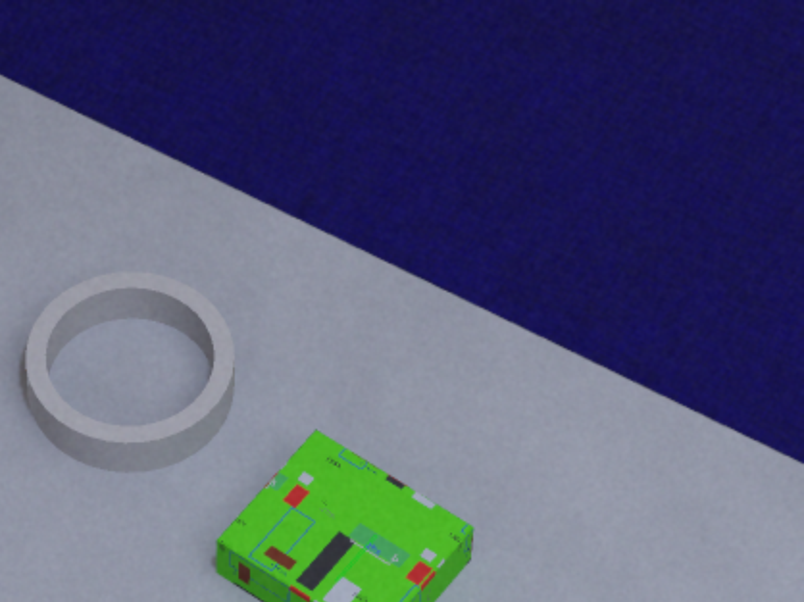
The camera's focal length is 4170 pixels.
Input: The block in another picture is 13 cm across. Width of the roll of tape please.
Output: 9 cm.
